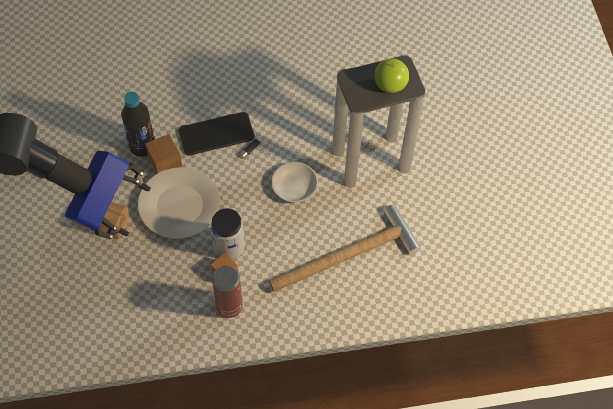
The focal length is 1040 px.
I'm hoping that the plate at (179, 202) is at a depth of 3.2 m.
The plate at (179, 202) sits 2.2 m from the camera.
